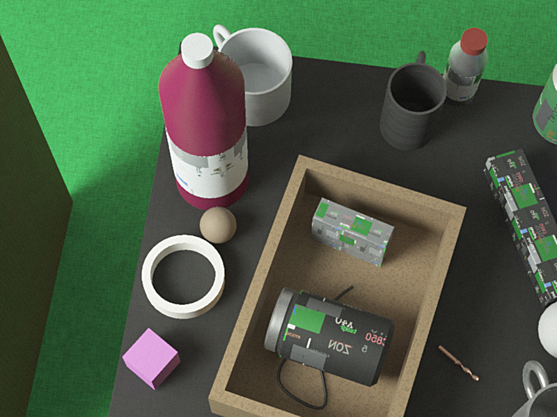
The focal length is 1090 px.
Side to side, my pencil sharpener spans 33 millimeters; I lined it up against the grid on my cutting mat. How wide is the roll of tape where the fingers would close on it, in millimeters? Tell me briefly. Around 92 millimeters, I'd say.
